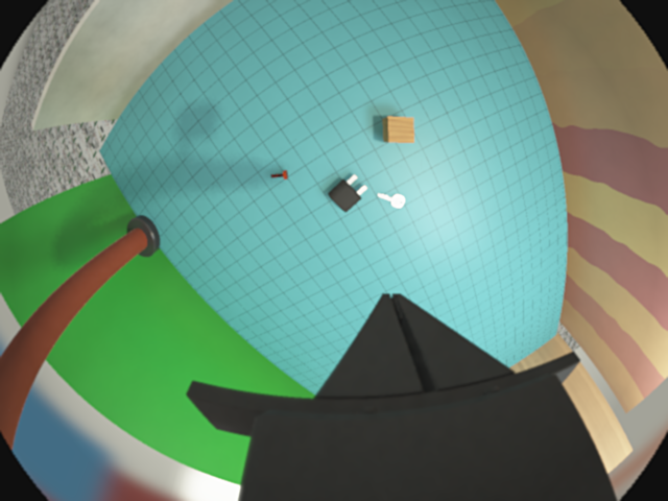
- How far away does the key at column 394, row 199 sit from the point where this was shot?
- Roughly 362 mm from the viewpoint.
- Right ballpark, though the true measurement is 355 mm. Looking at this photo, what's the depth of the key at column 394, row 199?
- That's 355 mm.
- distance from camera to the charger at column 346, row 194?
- The depth is 331 mm.
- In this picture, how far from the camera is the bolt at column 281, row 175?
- 331 mm.
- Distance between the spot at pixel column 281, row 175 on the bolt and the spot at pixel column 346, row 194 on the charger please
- Straight line: 100 mm.
